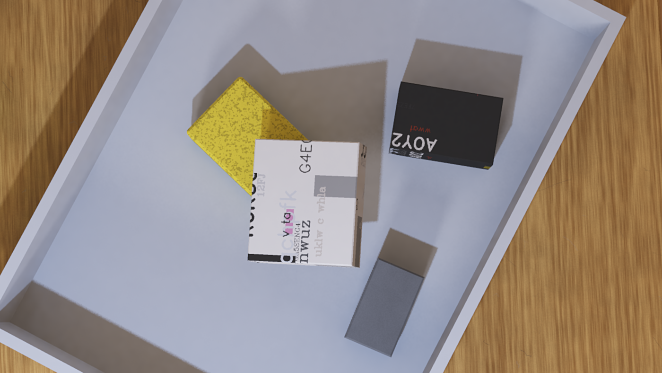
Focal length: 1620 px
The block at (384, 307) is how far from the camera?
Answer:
1.147 m
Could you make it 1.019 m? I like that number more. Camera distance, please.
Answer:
1.147 m
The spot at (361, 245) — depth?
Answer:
1.185 m
